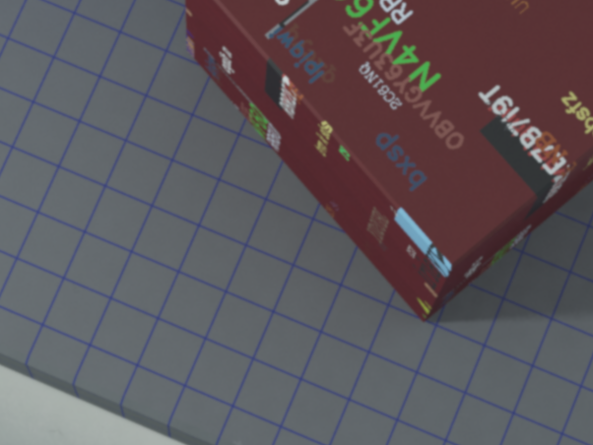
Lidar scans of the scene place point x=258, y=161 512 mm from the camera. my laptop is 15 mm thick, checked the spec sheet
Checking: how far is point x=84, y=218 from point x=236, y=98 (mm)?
41

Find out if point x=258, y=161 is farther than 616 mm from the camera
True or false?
false

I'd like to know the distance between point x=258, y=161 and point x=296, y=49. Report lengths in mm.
60

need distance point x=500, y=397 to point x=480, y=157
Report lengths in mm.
70

